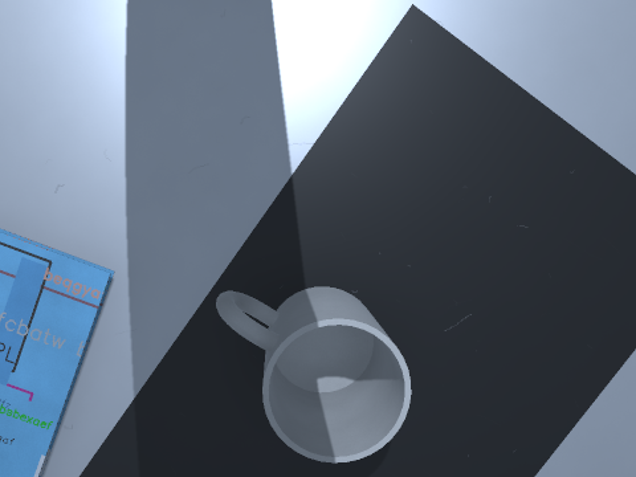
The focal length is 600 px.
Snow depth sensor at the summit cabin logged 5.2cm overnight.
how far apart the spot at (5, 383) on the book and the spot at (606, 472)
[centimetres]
approximately 39.9cm

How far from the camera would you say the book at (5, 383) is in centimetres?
approximately 36.7cm

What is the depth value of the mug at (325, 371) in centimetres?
approximately 38.6cm

